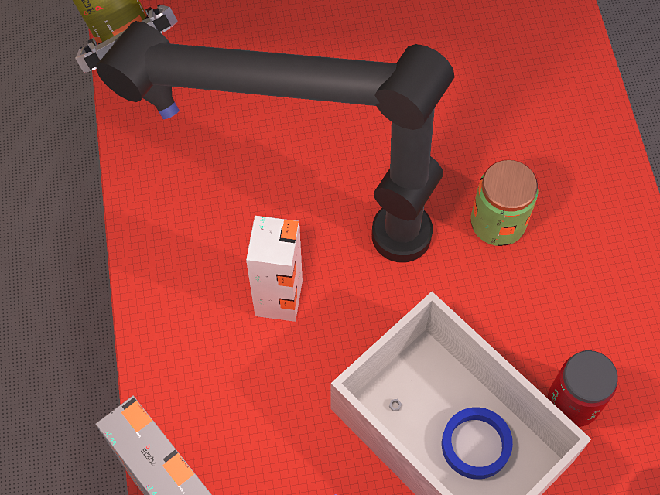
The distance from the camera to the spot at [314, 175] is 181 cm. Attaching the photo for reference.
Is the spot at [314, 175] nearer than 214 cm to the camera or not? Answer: yes
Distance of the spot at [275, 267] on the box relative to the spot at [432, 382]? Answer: around 31 cm
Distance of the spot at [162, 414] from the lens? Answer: around 164 cm
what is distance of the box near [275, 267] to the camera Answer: around 153 cm
